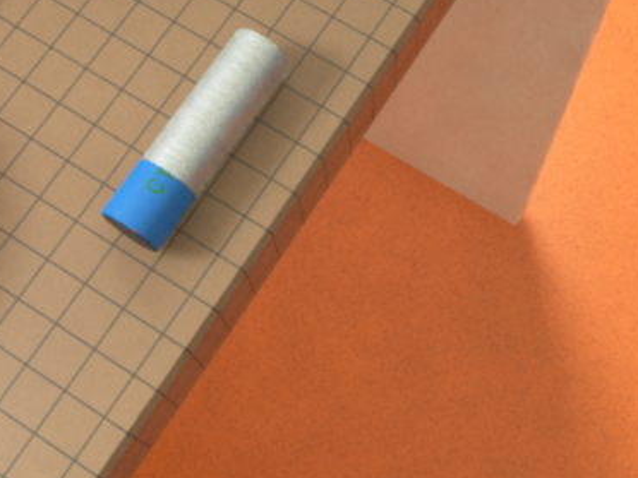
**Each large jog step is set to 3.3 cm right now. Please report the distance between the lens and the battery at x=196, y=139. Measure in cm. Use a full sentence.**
The camera is separated from the battery at x=196, y=139 by 28.8 cm.

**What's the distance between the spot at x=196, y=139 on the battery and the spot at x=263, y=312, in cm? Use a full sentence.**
Going straight from the spot at x=196, y=139 on the battery to the spot at x=263, y=312 covers 87.2 cm.

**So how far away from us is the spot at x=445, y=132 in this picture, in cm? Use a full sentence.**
Relative to the camera, the spot at x=445, y=132 sits at a depth of 105.1 cm.

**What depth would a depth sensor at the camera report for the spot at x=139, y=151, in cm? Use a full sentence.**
Relative to the camera, the spot at x=139, y=151 sits at a depth of 30.7 cm.

